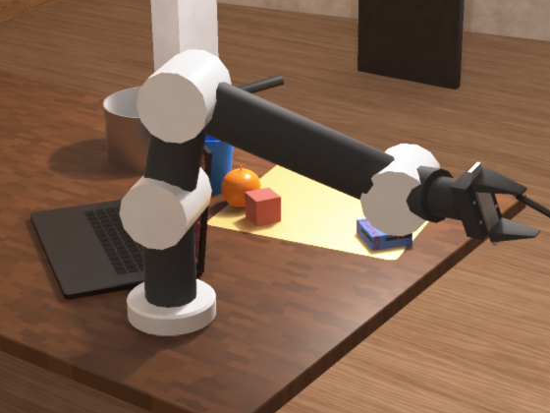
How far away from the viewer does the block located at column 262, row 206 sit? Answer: ~7 ft
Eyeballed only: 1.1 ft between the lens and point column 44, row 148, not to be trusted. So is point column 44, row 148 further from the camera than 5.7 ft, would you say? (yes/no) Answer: yes
